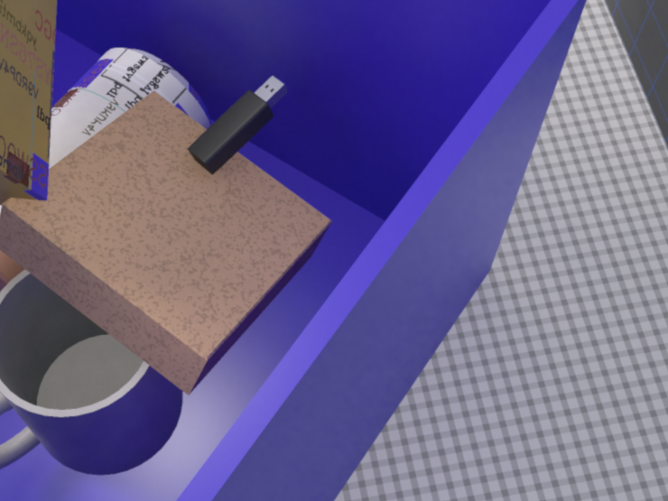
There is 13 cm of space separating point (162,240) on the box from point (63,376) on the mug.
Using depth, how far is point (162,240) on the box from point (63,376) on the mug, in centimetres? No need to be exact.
13 cm
